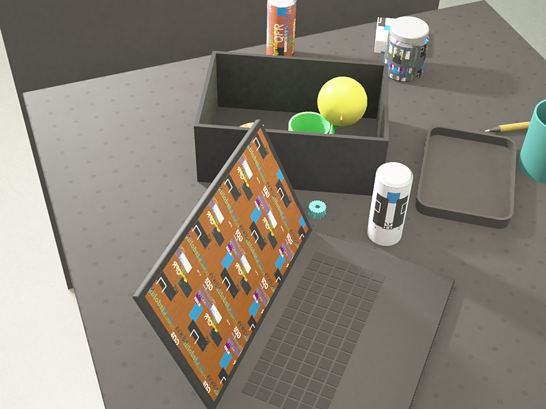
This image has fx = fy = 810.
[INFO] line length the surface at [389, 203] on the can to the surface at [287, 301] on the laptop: 20 centimetres
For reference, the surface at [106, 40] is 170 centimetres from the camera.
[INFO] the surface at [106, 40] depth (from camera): 170 centimetres
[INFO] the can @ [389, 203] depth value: 118 centimetres
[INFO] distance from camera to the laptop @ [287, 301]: 116 centimetres
